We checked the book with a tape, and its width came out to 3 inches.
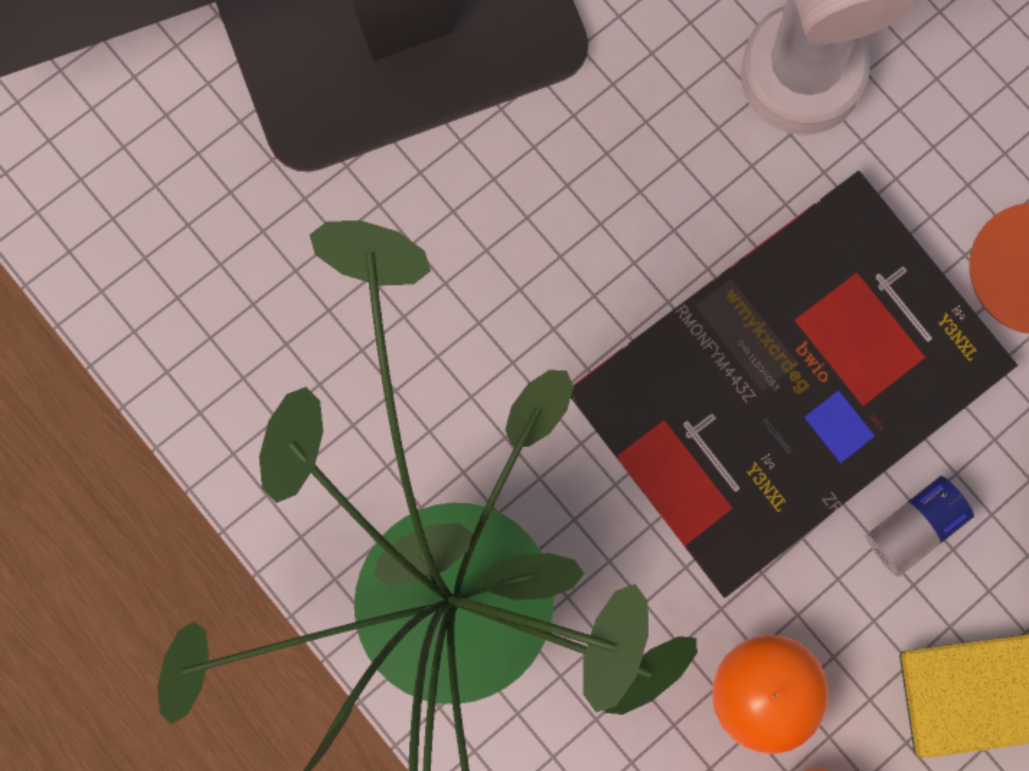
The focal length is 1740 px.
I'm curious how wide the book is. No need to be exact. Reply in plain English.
The book measures 3 inches across.
